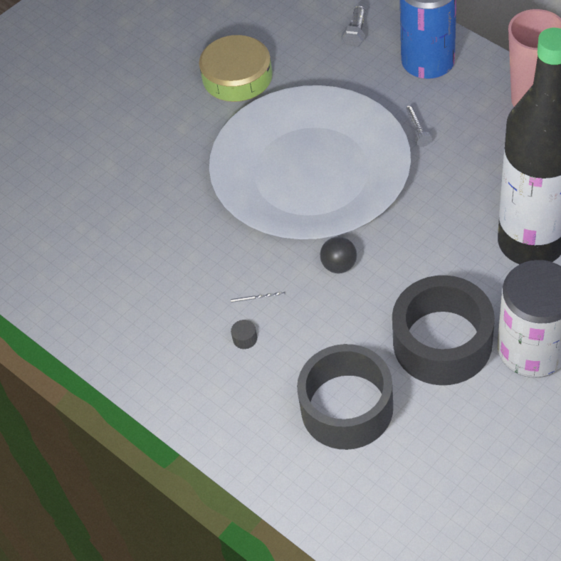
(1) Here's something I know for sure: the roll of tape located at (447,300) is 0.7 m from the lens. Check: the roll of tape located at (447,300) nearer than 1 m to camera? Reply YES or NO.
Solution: YES
